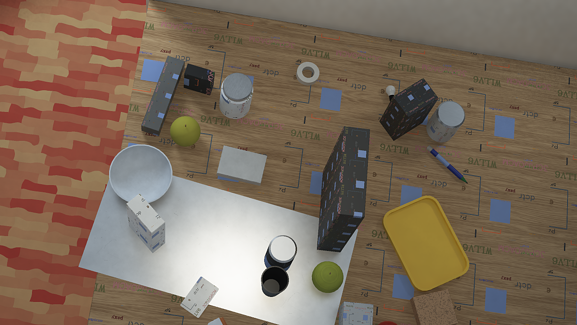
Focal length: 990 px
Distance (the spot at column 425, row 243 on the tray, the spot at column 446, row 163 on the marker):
0.22 meters
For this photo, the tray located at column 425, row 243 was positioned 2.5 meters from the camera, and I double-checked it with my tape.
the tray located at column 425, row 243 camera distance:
2.5 meters
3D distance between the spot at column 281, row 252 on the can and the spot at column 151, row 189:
0.38 meters
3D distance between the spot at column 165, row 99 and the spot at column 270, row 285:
0.54 meters
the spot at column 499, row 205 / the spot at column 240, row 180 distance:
0.67 meters
